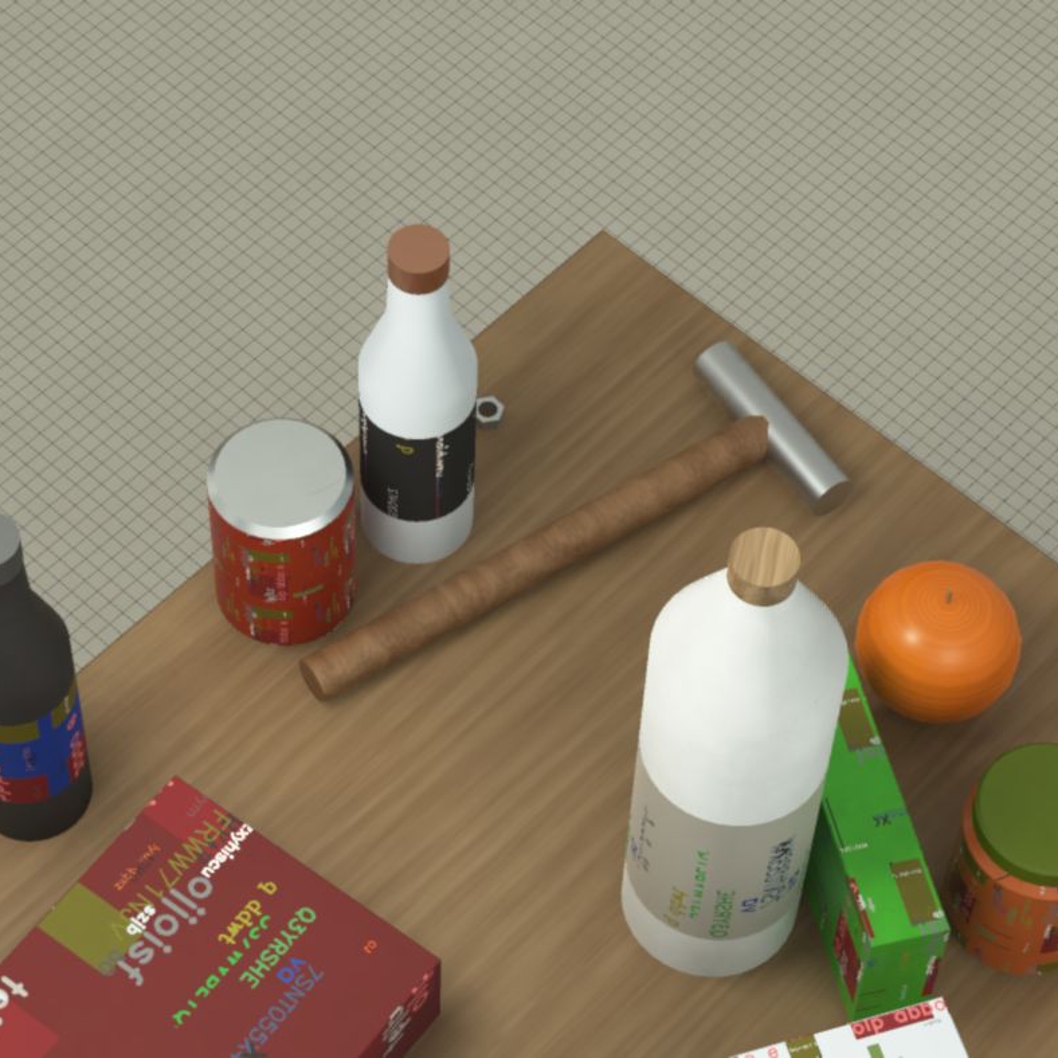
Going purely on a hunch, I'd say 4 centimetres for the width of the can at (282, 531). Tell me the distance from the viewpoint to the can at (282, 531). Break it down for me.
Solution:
Actual span ≈ 7.2 cm
Endpoints: (211, 534), (354, 530)
Span in pixels = sqrt((354 - 211)^2 + (534 - 530)^2) = 143 px
Focal length ≈ 3370 px
Distance = focal length * actual span / span in pixels = 3370 * 7.2 / 143 = 169.7 cm
